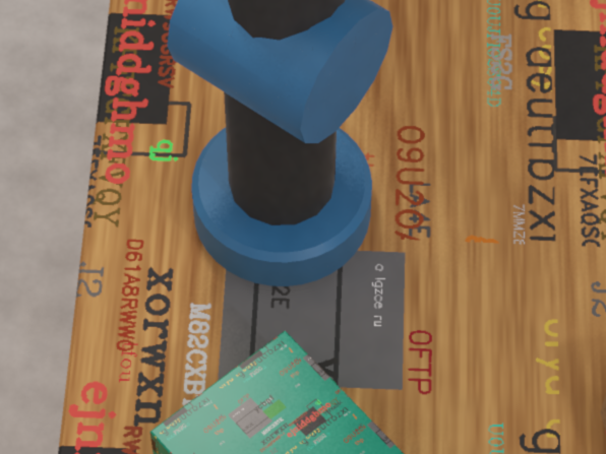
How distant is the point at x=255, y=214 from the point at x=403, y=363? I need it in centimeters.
11.6 centimeters
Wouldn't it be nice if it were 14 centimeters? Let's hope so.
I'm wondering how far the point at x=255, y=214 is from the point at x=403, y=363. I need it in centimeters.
11.6 centimeters
